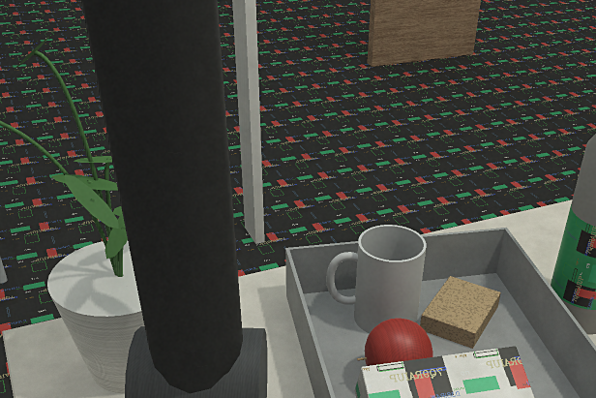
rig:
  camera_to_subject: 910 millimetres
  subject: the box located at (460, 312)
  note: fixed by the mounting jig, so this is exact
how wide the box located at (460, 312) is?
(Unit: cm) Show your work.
Distance from the camera = 91.0 cm (your figure)
Edges: (431, 300), (488, 321)
Span in pixels = √((488 − 431)² + (321 − 300)²) = 61 px
Focal length ≈ 730 px
Real span = distance from the camera × span in pixels ÷ focal length = 91.0 × 61 ÷ 730 = 7.6 cm
